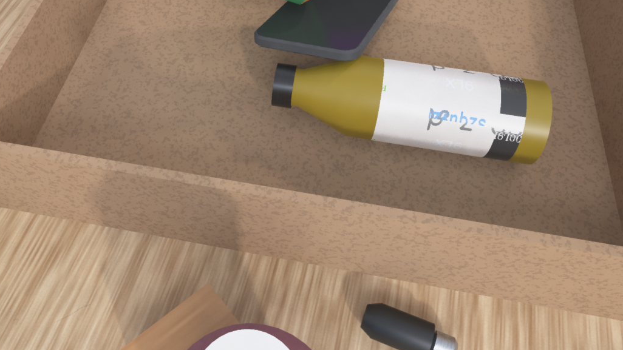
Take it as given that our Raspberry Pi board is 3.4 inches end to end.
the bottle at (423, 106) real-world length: 6.8 inches
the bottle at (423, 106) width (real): 2.1 inches
